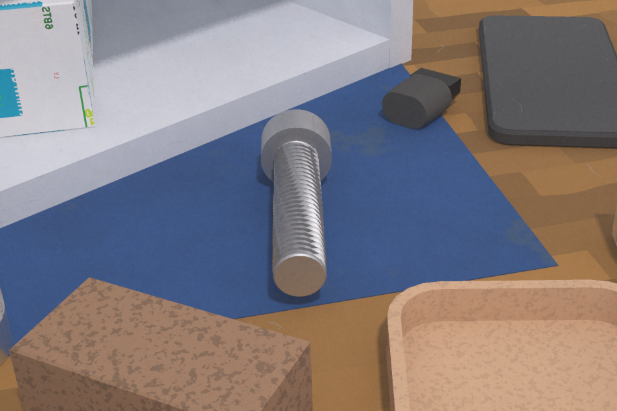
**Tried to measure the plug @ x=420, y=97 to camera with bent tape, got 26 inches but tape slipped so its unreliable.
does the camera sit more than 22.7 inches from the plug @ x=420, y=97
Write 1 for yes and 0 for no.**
0

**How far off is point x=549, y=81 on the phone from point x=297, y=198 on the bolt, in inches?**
7.4 inches.

